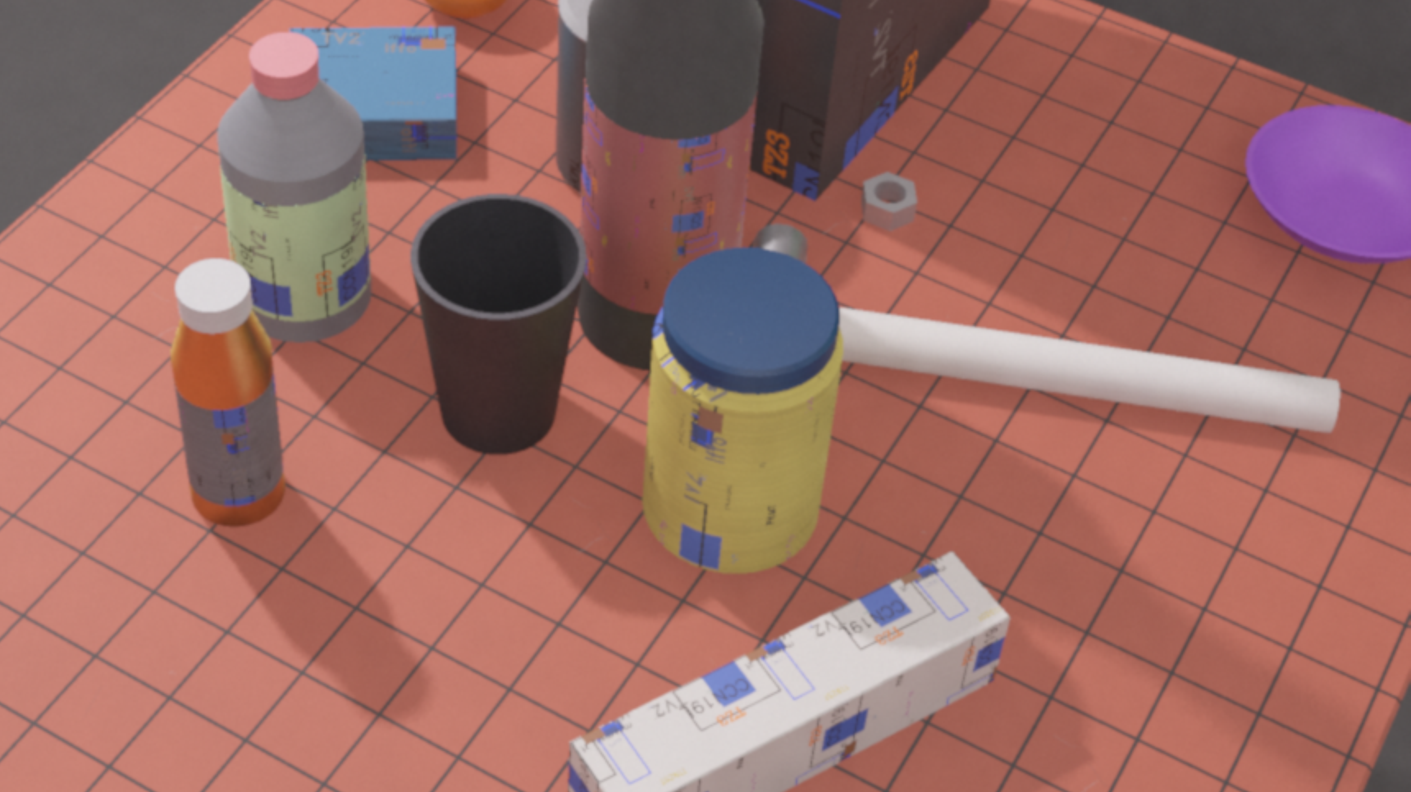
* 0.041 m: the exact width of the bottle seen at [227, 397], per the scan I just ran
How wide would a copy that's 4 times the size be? 0.164 m
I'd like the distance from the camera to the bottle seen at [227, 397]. 0.996 m
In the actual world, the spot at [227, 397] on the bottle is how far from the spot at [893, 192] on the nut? 0.386 m
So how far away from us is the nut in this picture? 1.215 m
